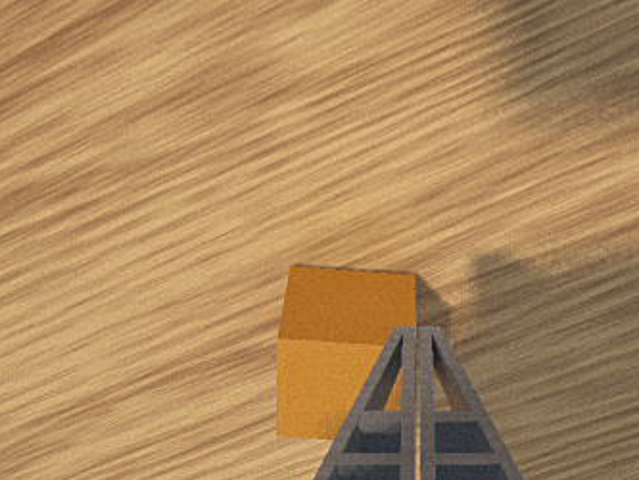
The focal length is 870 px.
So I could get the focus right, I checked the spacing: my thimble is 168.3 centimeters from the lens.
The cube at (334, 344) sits 15.3 centimeters from the camera.
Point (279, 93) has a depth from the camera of 15.3 centimeters.
